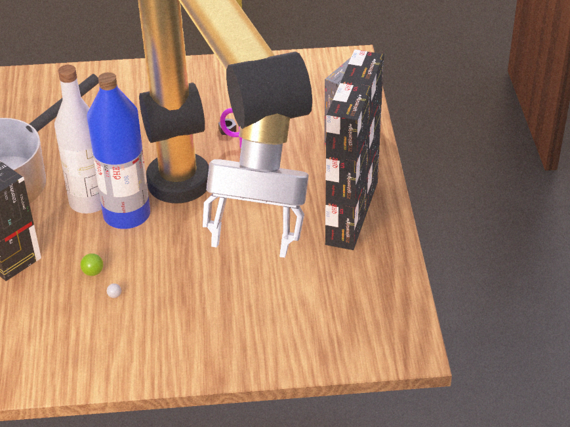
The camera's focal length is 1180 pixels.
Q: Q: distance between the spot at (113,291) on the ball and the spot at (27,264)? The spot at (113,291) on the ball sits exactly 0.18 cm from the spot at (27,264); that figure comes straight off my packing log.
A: I think there's been a mix-up: it looks like 0.18 m, not 0.18 cm.
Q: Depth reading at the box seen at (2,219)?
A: Estimated at 2 m.
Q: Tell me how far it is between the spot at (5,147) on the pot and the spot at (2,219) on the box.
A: Roughly 0.35 m.
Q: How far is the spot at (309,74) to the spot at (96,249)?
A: Estimated: 0.66 m.
